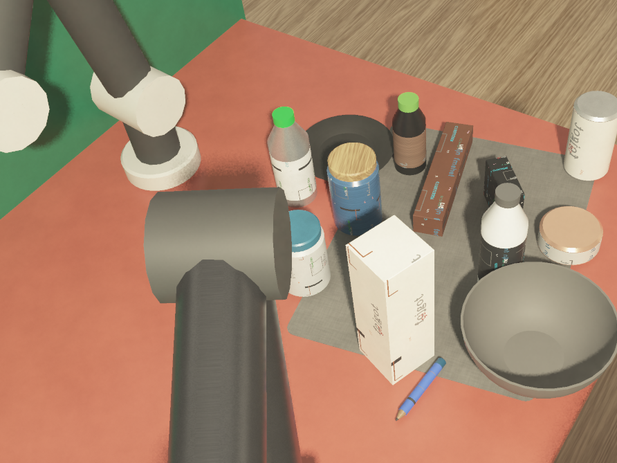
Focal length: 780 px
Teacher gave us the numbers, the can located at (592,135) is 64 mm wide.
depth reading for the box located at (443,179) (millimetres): 1146
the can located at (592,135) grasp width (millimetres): 64
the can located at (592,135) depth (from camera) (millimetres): 1097
